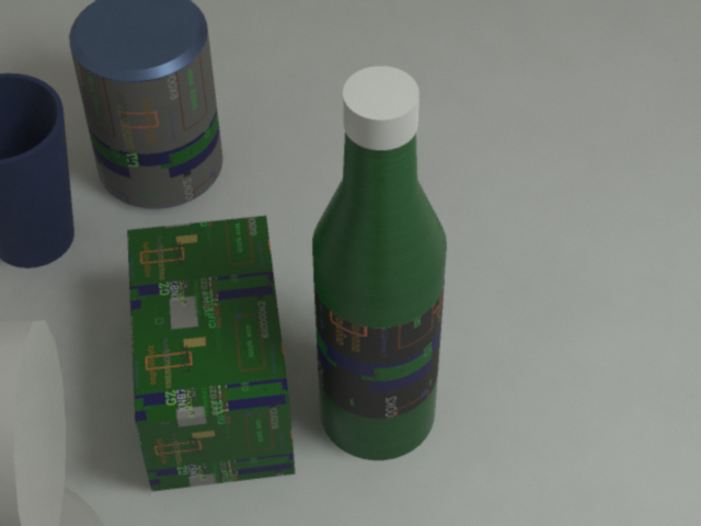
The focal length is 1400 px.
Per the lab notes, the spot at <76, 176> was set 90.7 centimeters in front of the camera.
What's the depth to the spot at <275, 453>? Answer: 74.8 centimeters
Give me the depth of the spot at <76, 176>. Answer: 90.7 centimeters
